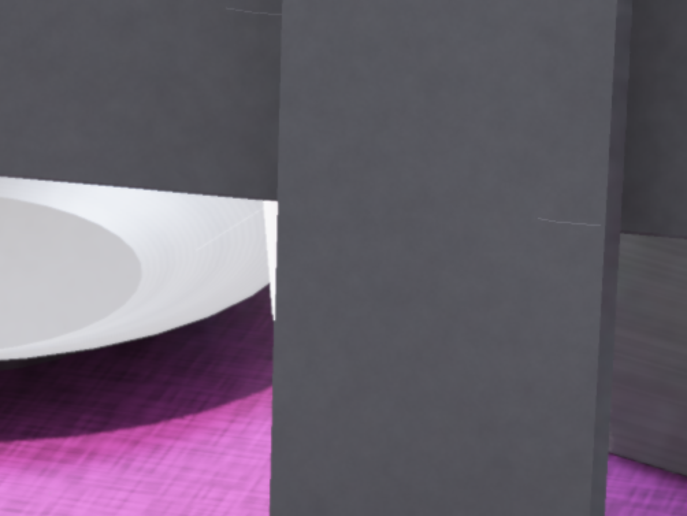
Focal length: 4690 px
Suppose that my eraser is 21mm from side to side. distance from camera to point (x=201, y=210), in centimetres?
It's roughly 116 cm from the lens.
